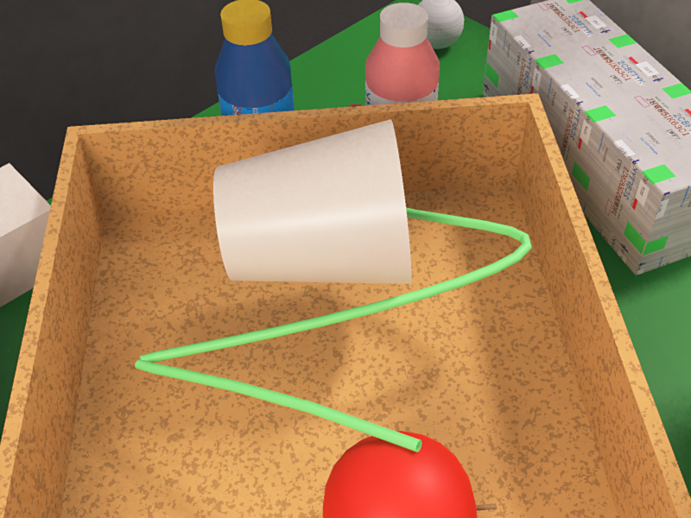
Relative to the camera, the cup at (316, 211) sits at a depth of 425 millimeters.
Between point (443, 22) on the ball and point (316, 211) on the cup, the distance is 319 millimeters.
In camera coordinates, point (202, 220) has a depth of 583 millimeters.
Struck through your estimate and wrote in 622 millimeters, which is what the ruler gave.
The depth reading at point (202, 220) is 622 millimeters.
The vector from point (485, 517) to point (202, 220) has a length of 292 millimeters.
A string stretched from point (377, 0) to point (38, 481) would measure 2247 millimeters.
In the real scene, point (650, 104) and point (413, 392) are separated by 256 millimeters, point to point.
